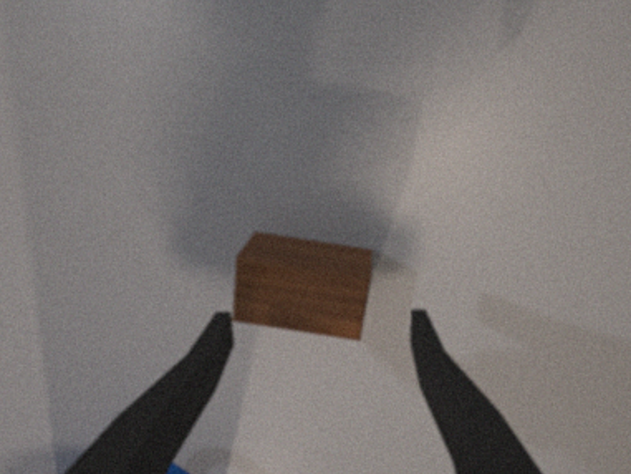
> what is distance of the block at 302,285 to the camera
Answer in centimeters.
16.2 cm
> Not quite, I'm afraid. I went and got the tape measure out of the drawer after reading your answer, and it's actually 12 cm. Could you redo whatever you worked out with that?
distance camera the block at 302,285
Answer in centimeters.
12 cm
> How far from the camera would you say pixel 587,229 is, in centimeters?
12.4 cm
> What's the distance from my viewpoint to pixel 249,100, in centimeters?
12.4 cm
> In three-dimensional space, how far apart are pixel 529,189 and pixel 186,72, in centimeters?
10.5 cm
